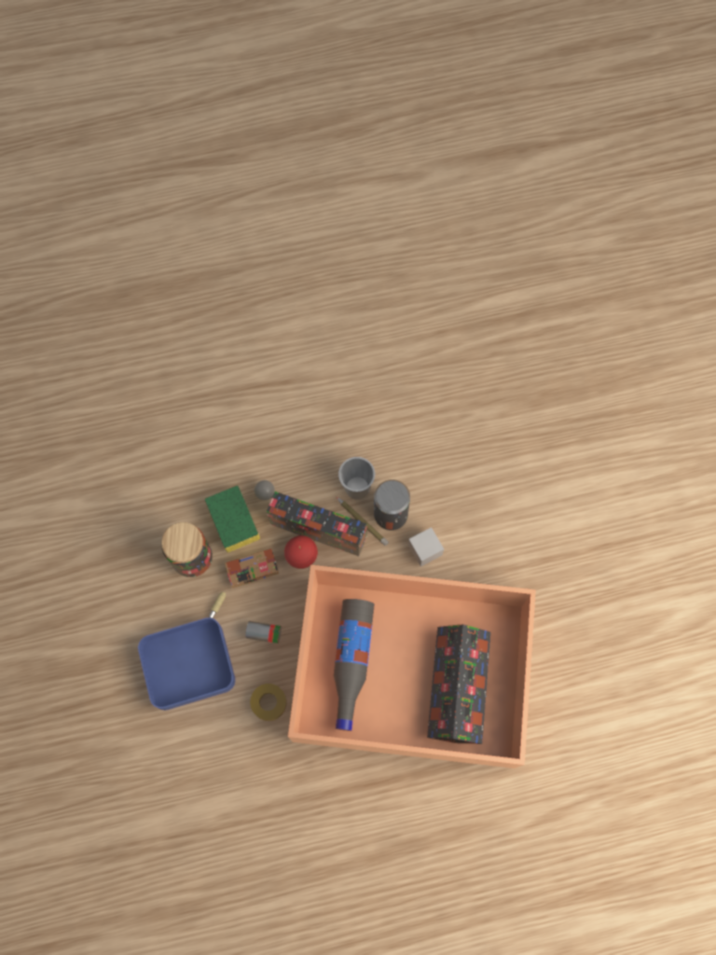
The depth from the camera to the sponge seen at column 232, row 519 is 1.98 m.
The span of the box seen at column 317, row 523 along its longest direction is 0.19 m.
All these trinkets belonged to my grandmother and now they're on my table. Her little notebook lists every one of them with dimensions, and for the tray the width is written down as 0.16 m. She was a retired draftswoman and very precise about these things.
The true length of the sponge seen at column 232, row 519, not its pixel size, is 0.12 m.
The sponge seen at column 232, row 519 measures 0.07 m across.
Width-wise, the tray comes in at 0.16 m.
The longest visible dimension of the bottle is 0.24 m.
